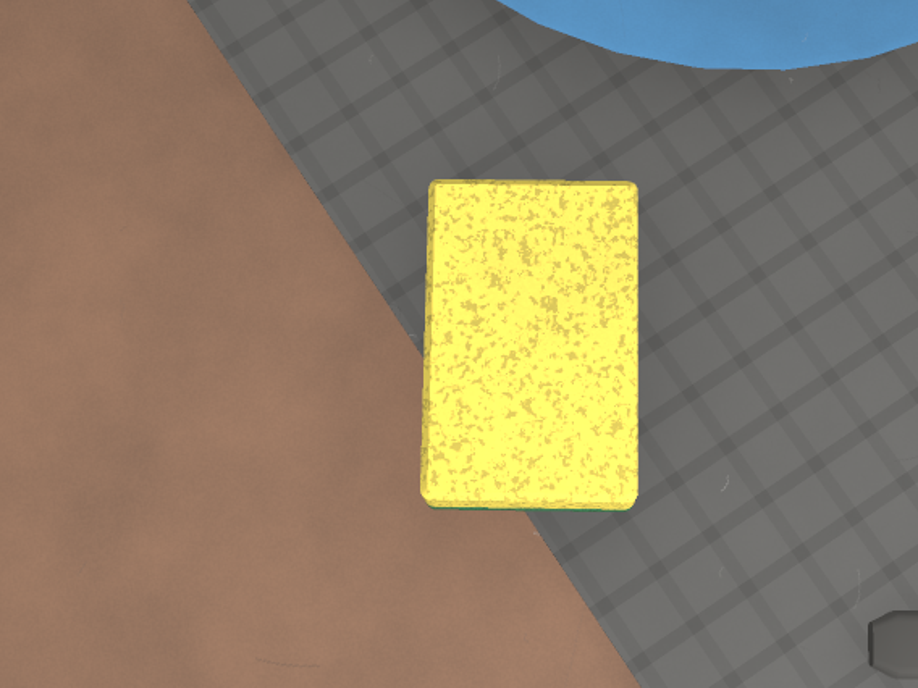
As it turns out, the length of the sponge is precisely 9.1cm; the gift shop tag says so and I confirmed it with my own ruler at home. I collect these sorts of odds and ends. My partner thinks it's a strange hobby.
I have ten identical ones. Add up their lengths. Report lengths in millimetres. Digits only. 910
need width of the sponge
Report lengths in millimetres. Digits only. 58
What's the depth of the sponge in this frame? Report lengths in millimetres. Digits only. 472
